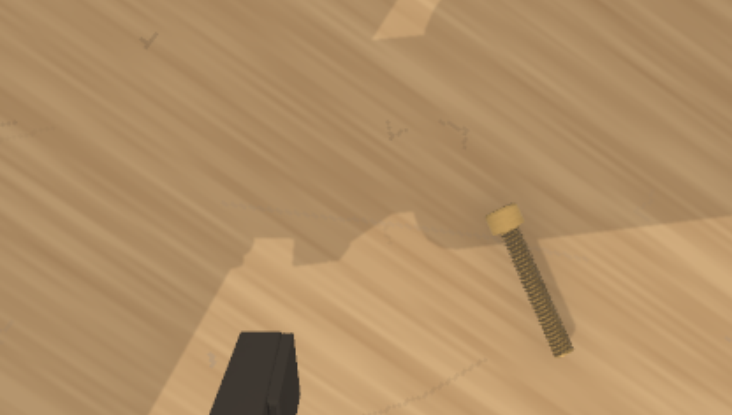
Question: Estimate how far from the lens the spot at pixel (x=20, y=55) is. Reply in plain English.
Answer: 176 mm, roughly.

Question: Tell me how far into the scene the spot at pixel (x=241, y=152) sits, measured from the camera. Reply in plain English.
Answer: 177 mm.

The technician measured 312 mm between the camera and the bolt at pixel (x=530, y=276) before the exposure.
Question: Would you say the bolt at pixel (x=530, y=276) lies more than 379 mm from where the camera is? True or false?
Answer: false

